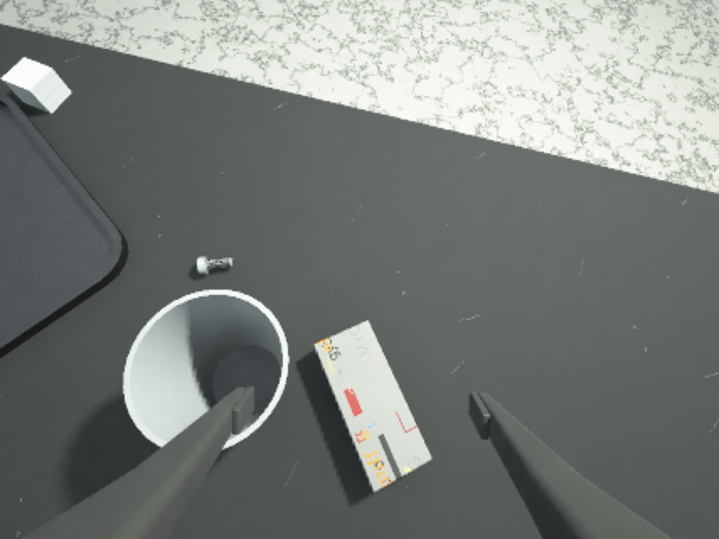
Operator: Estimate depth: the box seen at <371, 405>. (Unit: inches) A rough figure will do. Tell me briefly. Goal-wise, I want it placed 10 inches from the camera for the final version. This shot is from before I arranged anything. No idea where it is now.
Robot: Roughly 11 inches from the viewpoint.
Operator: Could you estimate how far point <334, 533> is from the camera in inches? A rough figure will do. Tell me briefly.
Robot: It's roughly 11 inches from the lens.
